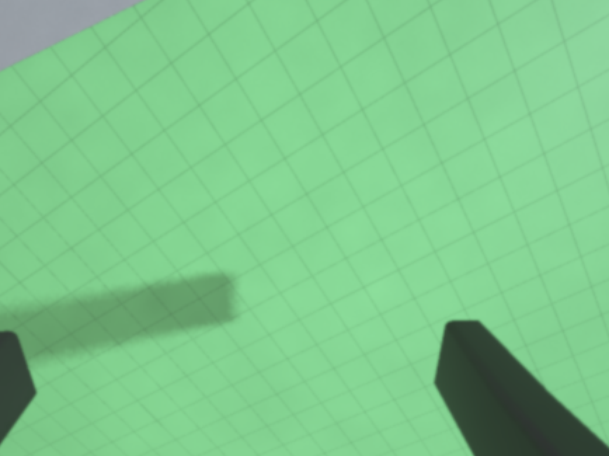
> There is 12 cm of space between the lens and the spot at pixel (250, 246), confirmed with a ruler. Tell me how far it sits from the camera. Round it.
12 cm
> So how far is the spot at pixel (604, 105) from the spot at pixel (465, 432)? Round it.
9 cm
